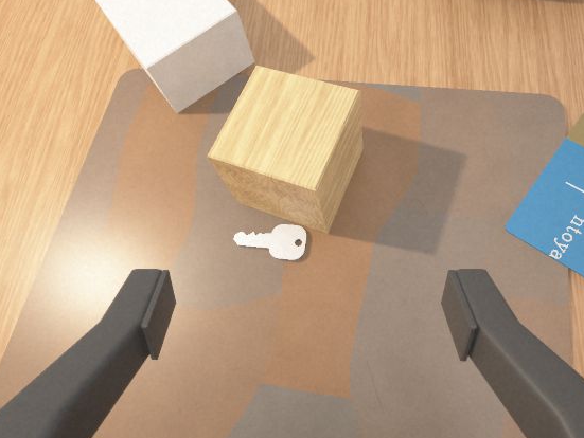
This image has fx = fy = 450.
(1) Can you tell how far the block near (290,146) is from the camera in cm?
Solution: 20.6 centimeters
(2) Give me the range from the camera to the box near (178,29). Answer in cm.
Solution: 26 centimeters
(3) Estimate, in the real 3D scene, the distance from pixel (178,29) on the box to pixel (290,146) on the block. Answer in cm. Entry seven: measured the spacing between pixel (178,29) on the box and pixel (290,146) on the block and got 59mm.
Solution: 5.9 centimeters
